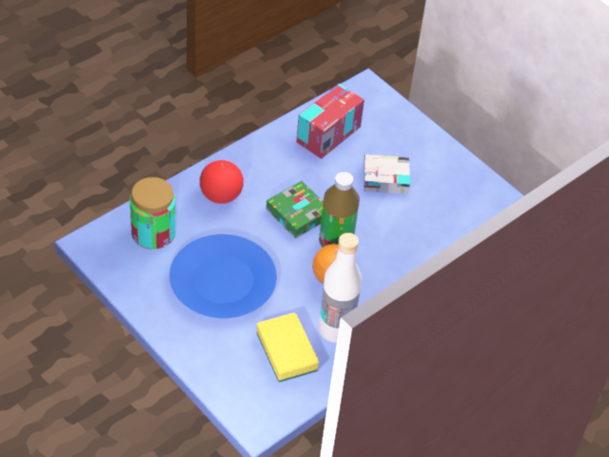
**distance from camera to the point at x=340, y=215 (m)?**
2.25 m

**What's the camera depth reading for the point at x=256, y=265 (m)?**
2.29 m

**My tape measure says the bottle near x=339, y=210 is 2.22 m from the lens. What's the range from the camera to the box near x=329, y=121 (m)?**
2.41 m

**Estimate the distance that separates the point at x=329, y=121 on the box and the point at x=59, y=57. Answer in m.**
1.71 m

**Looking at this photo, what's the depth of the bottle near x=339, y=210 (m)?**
2.22 m

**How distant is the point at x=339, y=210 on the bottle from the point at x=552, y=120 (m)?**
0.53 m

